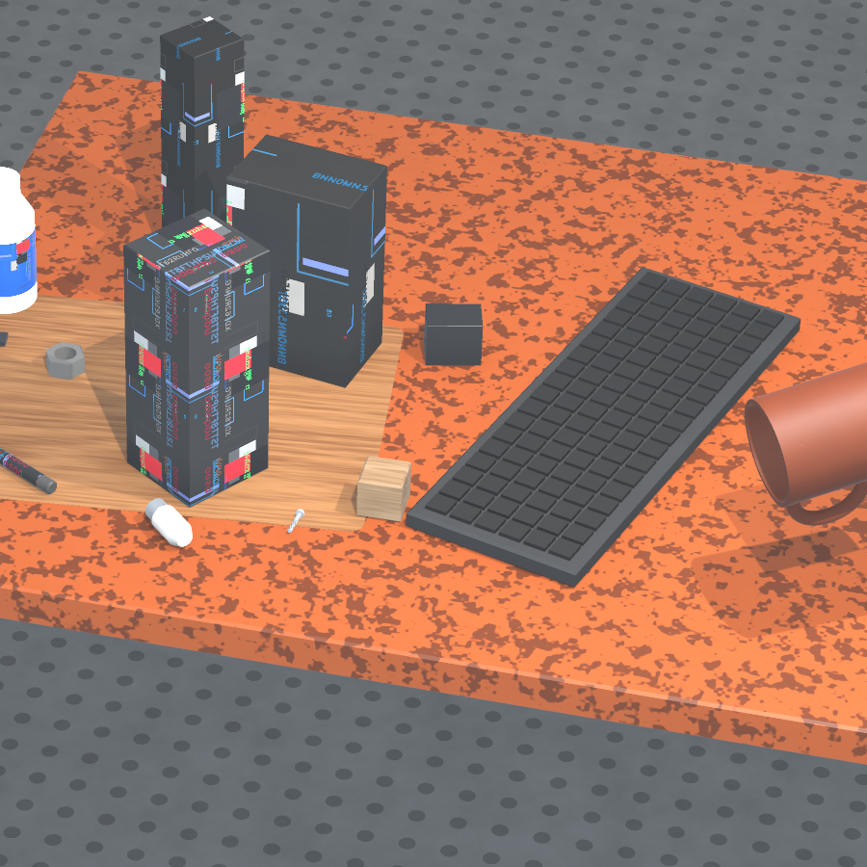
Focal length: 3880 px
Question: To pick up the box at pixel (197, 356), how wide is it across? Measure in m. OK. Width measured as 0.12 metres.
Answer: 0.12 metres

